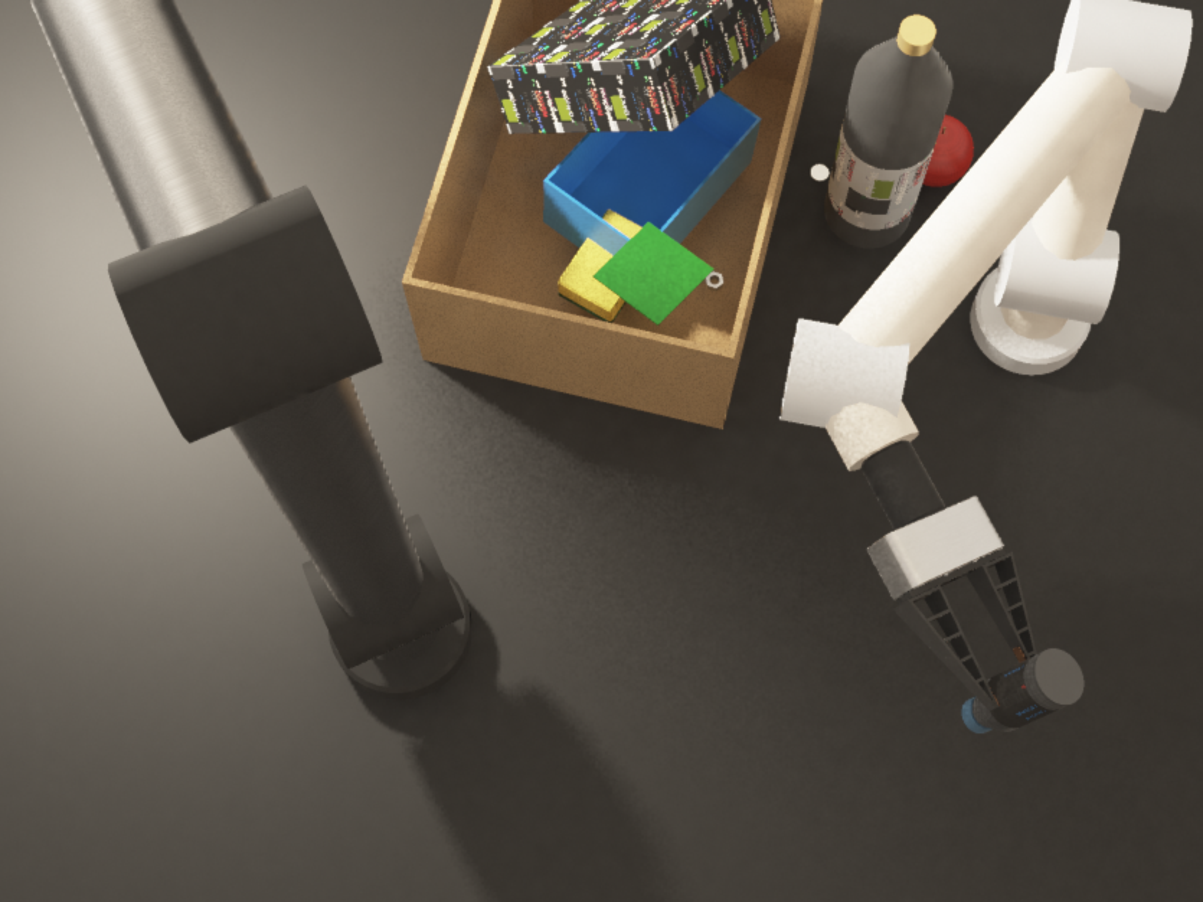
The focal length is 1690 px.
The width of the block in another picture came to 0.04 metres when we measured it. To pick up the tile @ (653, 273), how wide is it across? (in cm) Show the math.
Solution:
Depth ~ 156.1 cm
Edges: (625, 245), (680, 300)
Apparent span = sqrt((680 - 625)**2 + (300 - 245)**2) = 78 px
True span = depth * apparent span / focal length = 156.1 * 78 / 1690 = 7.2 cm
